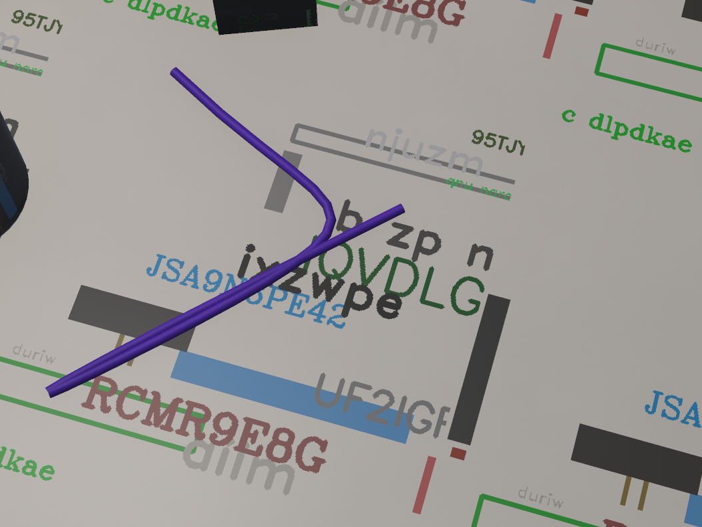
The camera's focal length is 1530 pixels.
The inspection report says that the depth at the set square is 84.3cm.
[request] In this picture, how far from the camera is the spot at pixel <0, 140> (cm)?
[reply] 54
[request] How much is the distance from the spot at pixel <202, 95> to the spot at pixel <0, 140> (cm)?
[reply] 9
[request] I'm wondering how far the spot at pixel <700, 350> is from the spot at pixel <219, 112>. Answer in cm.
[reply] 20.5
